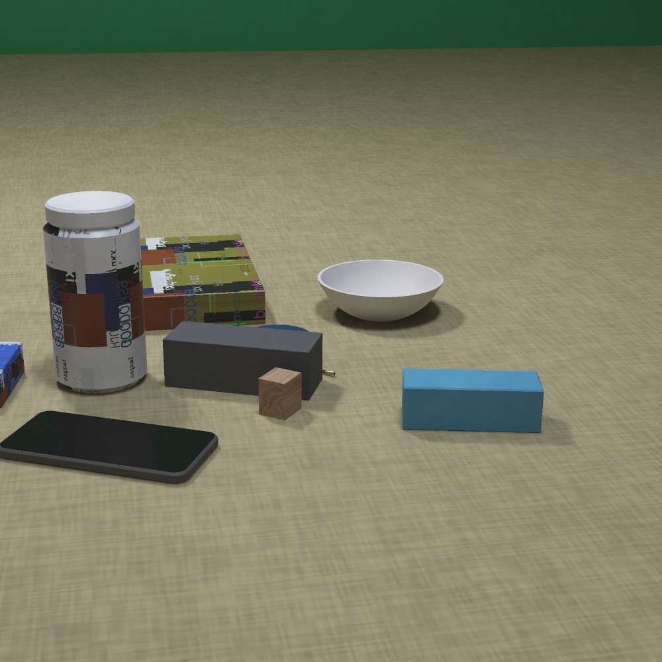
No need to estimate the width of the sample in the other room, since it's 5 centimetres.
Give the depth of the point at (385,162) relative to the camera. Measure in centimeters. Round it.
Roughly 173 centimetres
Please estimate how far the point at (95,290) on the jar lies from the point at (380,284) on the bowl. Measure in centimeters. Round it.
Roughly 34 centimetres
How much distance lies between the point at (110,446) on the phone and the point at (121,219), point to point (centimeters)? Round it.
Roughly 18 centimetres
